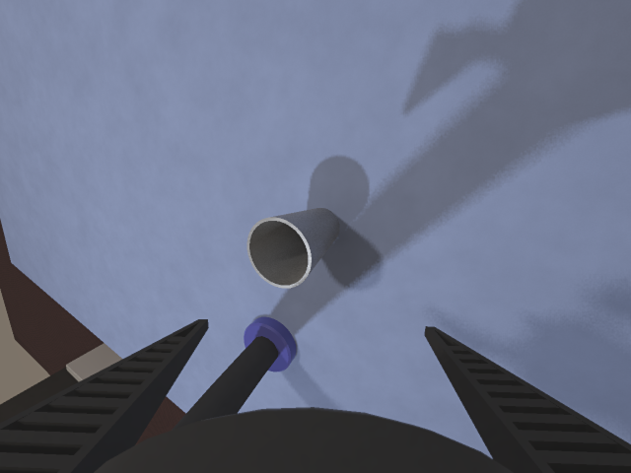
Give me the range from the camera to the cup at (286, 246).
285 millimeters
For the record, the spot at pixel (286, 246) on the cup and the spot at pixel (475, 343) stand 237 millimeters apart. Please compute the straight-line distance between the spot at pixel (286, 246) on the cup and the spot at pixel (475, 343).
237 millimeters
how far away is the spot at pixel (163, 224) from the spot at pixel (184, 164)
129 millimeters
